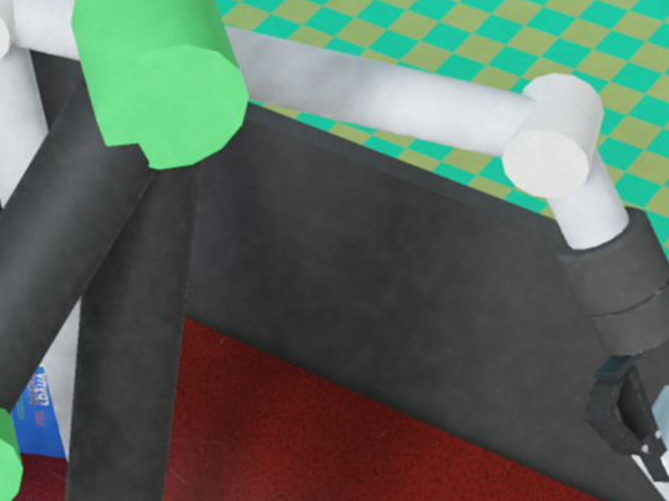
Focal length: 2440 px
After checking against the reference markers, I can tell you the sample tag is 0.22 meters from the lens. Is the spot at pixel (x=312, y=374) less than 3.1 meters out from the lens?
Yes.
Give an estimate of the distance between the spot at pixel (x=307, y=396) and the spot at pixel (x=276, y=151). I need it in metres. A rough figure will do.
0.2 meters.
